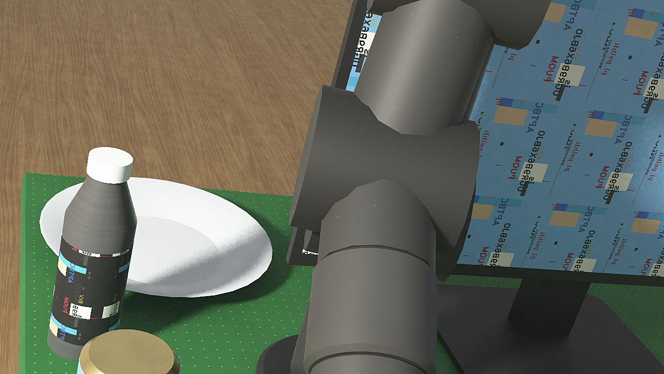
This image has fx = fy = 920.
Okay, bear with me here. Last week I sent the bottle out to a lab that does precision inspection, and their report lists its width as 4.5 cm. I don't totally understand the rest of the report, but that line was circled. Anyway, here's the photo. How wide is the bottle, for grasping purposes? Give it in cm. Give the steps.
Real size ~ 4.5 cm (as stated)
Answer: 4.5 cm
